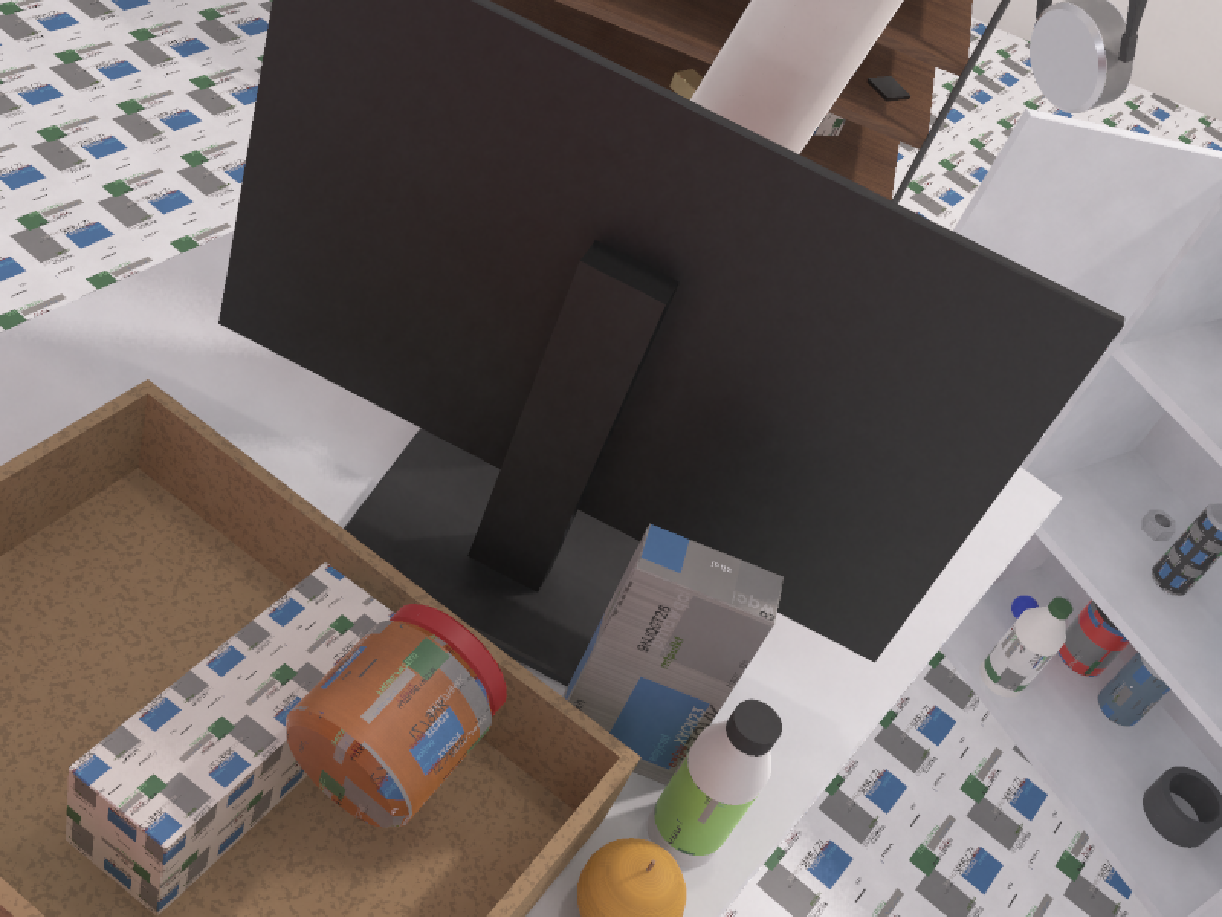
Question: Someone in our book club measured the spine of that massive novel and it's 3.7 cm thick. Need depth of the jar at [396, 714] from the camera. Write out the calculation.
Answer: Physical size ≈ 11.9 cm
Opposite edges: (324, 792), (474, 636)
Size in the image = √((474 − 324)² + (792 − 636)²) = 216 px
Focal length ≈ 1480 px
Depth = focal length × physical size / size in the image = 1480 × 11.9 / 216 = 81.5 cm
